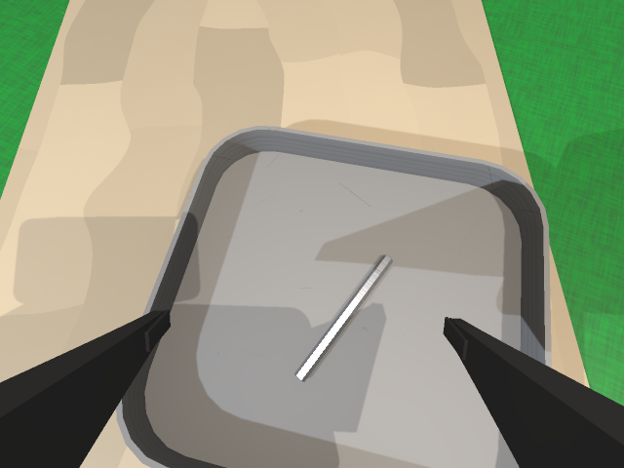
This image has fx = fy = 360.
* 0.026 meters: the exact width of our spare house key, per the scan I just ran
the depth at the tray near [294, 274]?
The distance from the camera to the tray near [294, 274] is 0.161 meters.
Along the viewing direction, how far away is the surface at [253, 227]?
The distance from the camera to the surface at [253, 227] is 0.171 meters.
